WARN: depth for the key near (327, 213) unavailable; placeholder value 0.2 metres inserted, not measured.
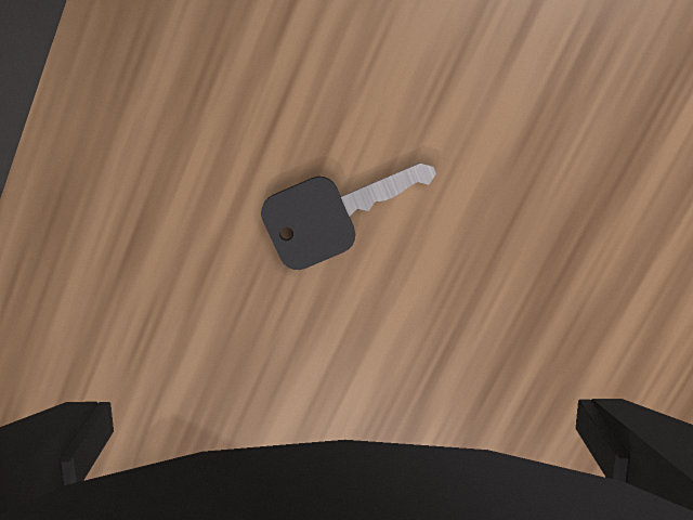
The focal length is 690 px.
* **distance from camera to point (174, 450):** 0.21 metres.
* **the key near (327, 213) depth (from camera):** 0.19 metres.
